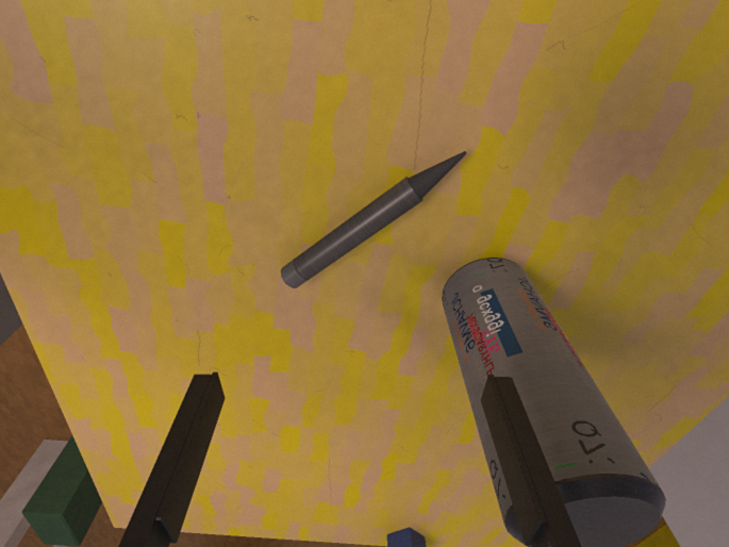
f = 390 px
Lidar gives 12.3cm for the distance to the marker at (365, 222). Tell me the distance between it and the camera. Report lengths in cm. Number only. 12.3
